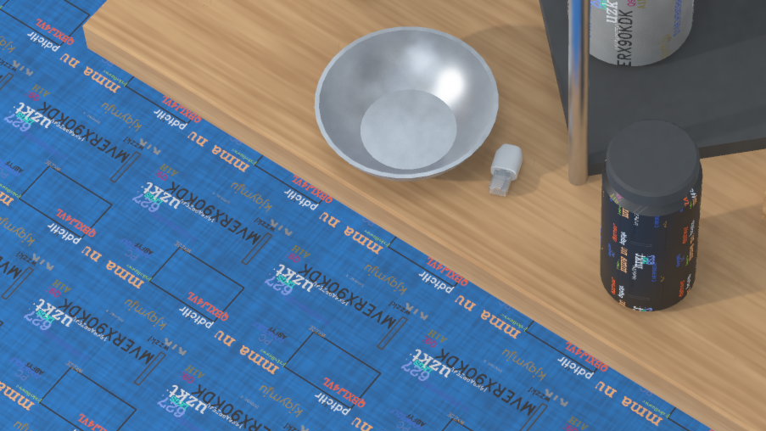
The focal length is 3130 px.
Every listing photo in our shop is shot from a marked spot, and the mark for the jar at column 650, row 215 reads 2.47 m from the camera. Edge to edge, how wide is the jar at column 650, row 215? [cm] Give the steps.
Distance from the camera ≈ 247.0 cm, as given
Edges: (601, 214), (699, 216)
Span in the image = √((699 - 601)² + (216 - 214)²) = 98 px
Physical span = distance from the camera · span in the image / focal length = 247.0 · 98 / 3130 = 7.7 cm
